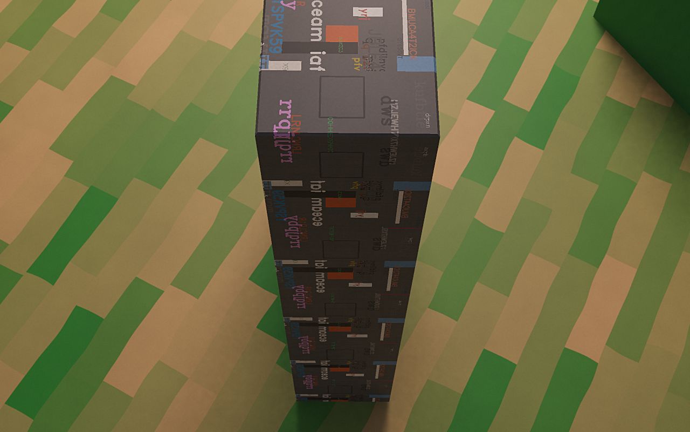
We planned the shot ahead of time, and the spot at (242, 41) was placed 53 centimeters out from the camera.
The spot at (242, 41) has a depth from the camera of 53 centimeters.
